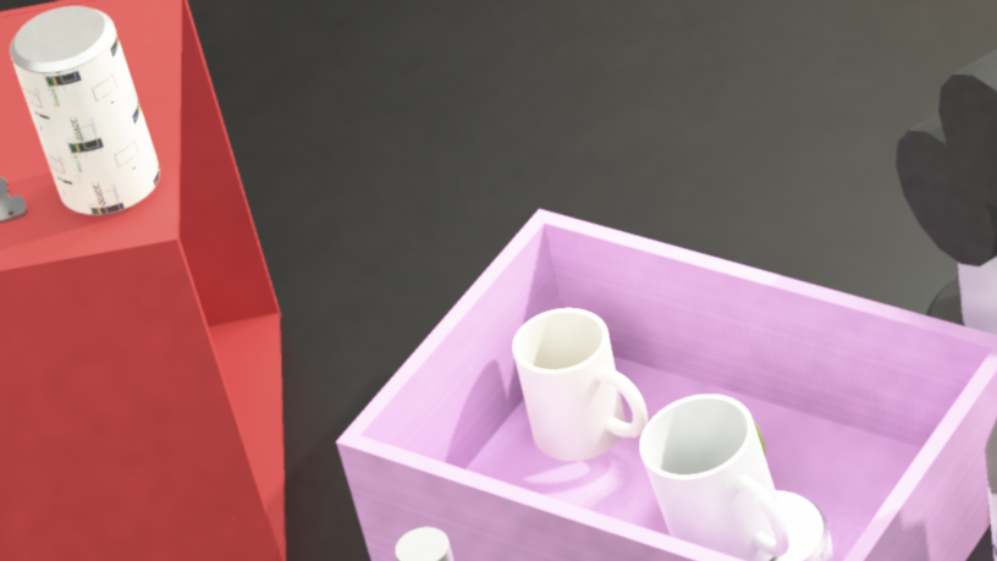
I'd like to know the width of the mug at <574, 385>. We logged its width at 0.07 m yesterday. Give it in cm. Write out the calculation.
Real span ≈ 7.0 cm (given)
Answer: 7.0 cm
